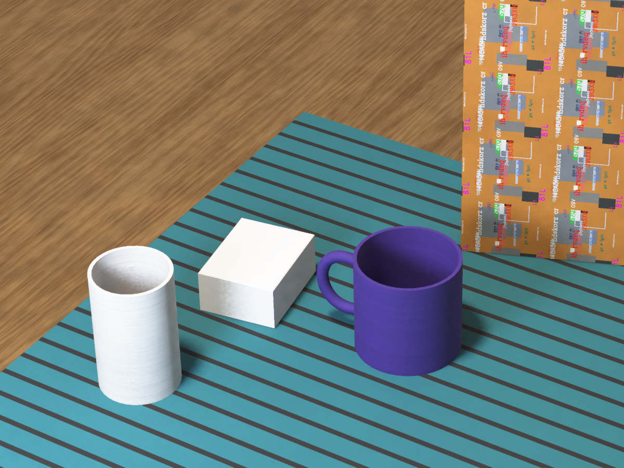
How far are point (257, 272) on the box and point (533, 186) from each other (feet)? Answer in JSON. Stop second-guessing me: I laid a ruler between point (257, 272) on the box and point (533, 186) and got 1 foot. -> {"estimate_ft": 1}
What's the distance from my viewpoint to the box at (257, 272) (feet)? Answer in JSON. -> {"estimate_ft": 7.6}
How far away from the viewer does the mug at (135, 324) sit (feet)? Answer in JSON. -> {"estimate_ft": 7.2}
